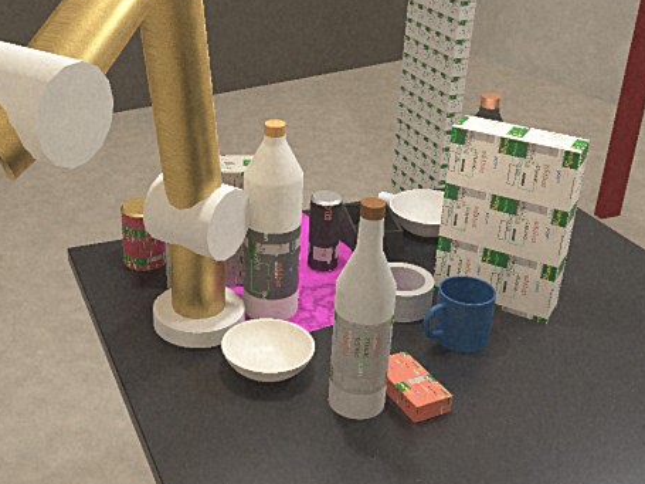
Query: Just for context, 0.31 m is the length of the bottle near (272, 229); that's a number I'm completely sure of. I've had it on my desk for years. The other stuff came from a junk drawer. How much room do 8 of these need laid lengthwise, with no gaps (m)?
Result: 2.48 m
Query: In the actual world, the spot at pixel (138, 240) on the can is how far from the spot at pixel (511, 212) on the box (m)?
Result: ~0.6 m
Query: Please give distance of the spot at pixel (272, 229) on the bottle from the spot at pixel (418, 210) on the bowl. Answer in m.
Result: ~0.49 m
